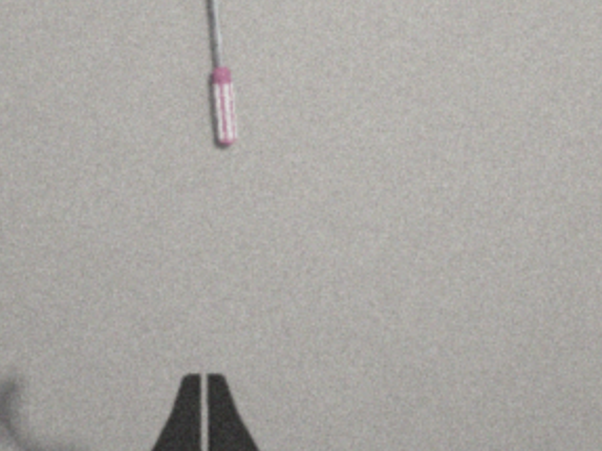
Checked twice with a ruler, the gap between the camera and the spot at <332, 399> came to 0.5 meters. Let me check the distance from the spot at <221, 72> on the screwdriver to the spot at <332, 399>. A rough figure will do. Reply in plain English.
Straight line: 0.27 meters.

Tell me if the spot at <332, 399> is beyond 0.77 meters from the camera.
nope

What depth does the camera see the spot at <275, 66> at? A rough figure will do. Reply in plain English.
That's 0.39 meters.

